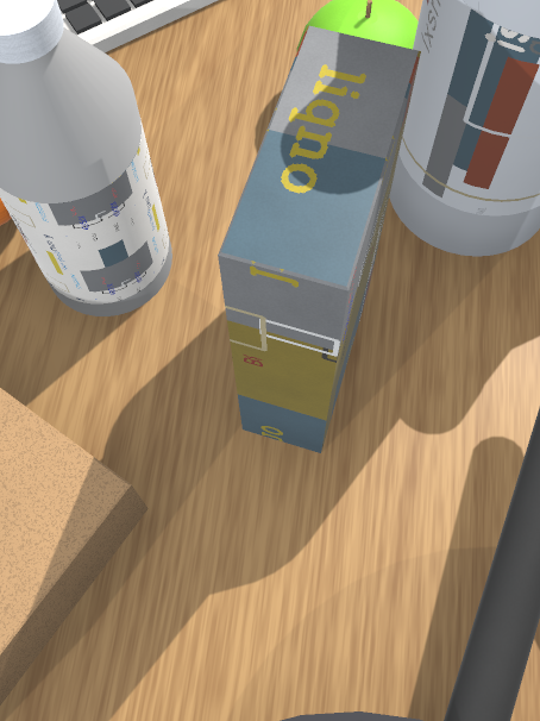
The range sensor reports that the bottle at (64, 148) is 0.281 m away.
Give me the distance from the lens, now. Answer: 0.281 m
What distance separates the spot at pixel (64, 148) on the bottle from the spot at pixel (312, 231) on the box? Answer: 0.108 m
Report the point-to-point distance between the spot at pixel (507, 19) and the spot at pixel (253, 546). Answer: 0.231 m
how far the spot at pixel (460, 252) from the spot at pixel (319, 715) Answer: 0.223 m
